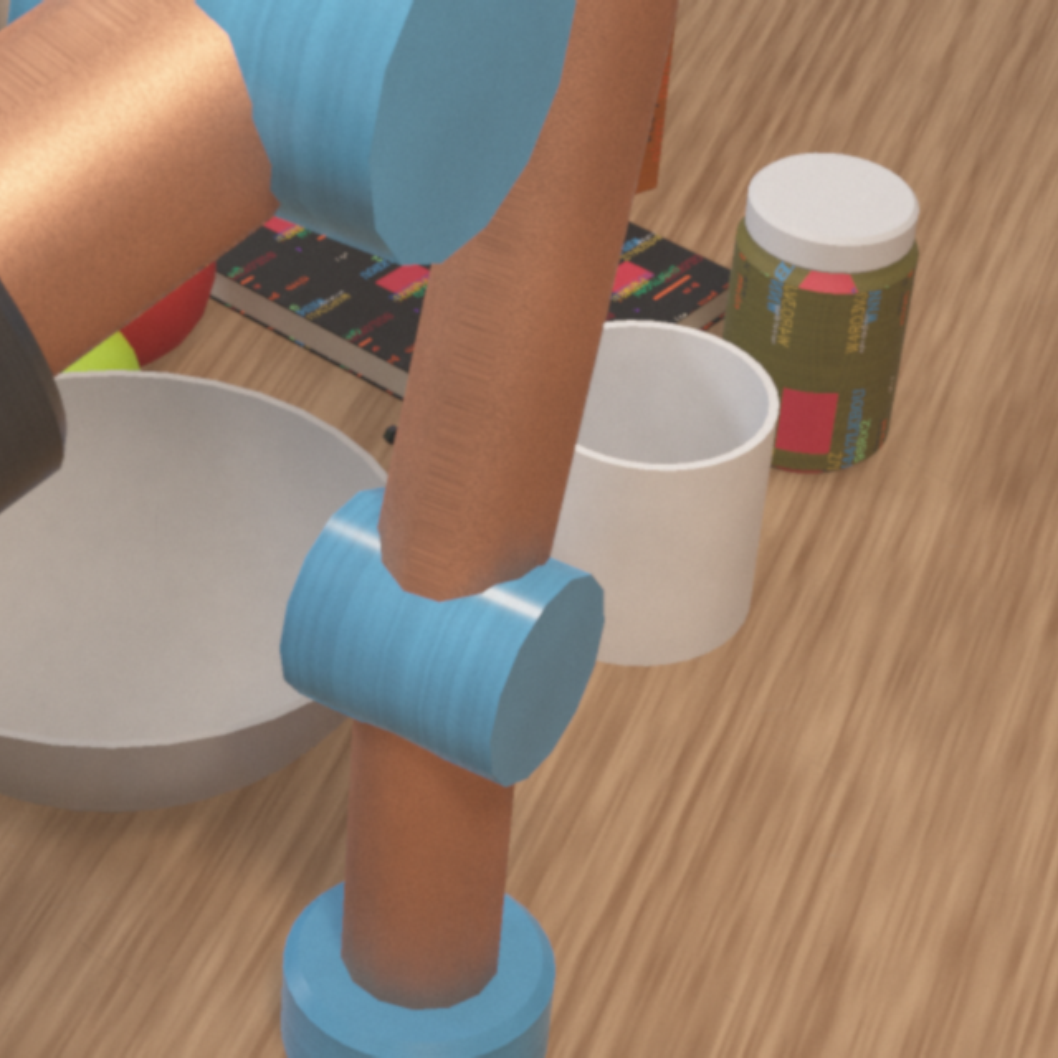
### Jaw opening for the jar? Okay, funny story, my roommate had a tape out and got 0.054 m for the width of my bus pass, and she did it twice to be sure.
Around 0.064 m

